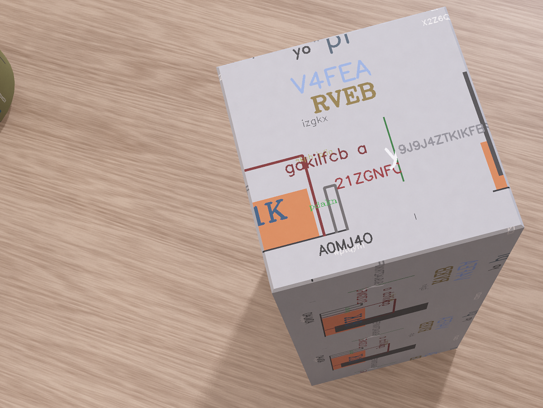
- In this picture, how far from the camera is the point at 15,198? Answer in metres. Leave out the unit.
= 0.457
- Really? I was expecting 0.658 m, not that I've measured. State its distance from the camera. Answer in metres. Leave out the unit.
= 0.457
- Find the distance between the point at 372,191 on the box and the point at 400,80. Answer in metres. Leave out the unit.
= 0.034
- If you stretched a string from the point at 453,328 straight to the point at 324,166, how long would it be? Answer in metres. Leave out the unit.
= 0.14
